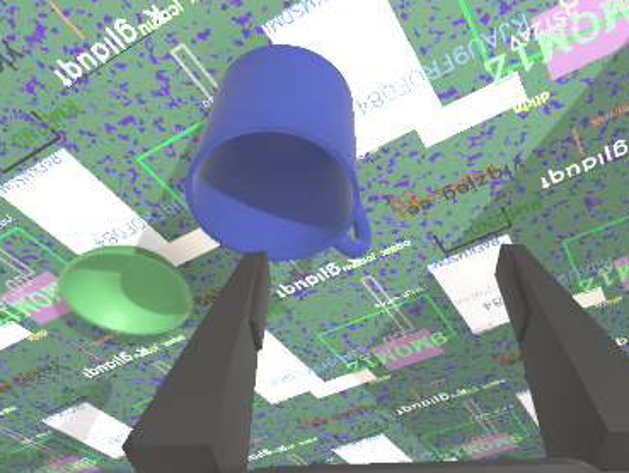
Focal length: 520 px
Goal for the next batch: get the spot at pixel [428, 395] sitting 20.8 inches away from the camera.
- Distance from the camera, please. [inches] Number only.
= 19.5
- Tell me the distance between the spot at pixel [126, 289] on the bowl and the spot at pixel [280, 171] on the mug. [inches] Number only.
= 6.4
